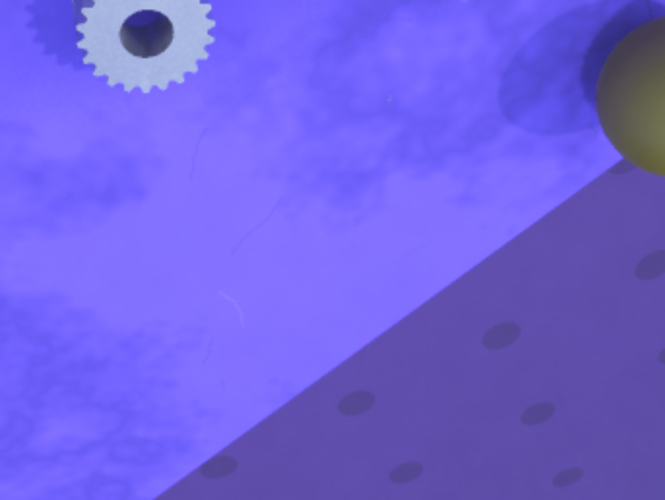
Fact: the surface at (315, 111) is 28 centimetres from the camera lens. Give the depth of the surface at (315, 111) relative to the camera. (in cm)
28 centimeters.

